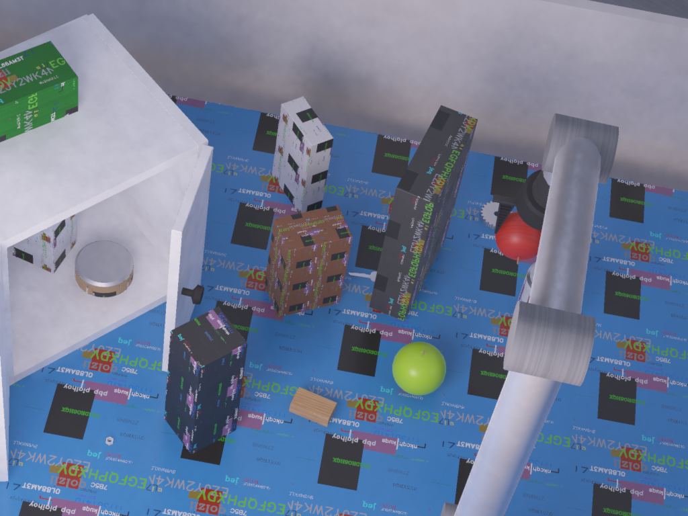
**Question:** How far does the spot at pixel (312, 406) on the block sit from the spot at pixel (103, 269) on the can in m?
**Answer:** It comes to 0.37 m.

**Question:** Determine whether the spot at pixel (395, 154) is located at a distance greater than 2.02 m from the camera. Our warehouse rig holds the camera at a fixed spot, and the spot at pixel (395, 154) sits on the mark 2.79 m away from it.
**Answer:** Yes.

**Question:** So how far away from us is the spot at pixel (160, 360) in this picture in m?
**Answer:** 2.5 m.

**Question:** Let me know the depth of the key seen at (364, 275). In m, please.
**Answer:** It's 2.63 m away.

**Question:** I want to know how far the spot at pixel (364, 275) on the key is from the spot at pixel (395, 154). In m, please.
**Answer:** 0.26 m

